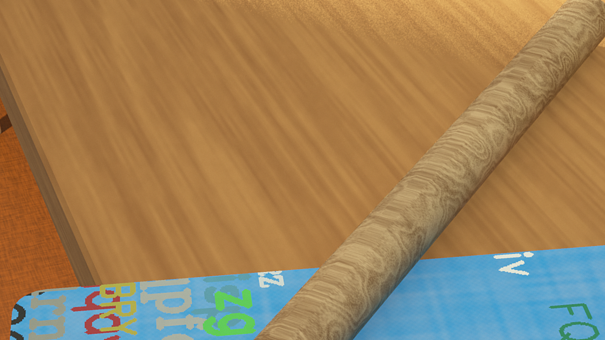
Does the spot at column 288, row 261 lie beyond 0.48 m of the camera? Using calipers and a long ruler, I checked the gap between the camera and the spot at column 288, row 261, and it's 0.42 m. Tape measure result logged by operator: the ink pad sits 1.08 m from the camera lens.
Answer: no
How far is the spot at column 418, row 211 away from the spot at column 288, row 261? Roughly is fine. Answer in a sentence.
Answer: A straight line from the spot at column 418, row 211 to the spot at column 288, row 261 would be 0.04 m long.
